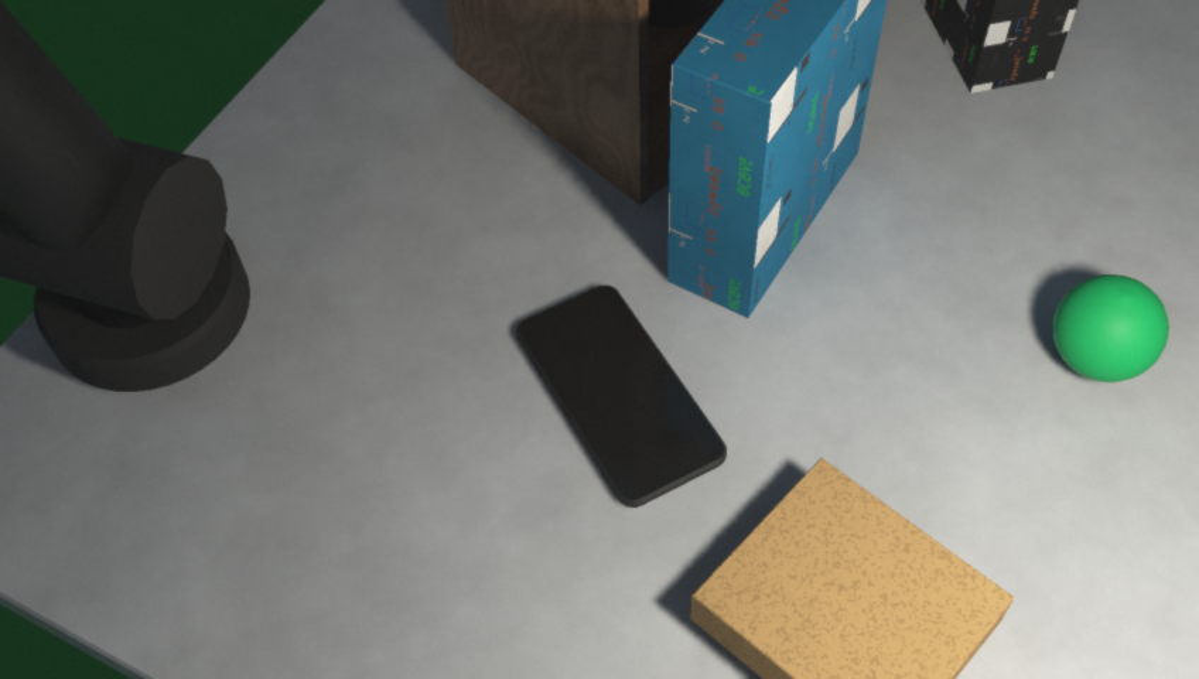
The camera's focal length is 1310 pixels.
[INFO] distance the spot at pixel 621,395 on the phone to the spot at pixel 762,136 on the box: 7.6 inches
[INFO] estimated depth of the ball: 30.5 inches
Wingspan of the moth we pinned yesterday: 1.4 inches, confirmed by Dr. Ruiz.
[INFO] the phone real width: 2.9 inches
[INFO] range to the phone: 32.3 inches
